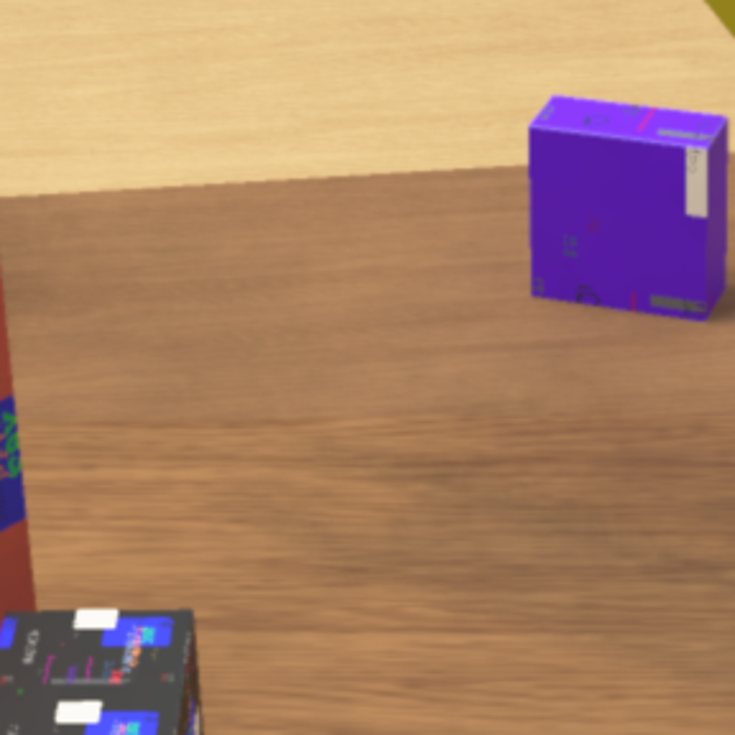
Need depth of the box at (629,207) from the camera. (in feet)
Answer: 4.2 ft
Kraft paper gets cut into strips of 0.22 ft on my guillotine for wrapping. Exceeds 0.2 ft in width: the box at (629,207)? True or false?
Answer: true
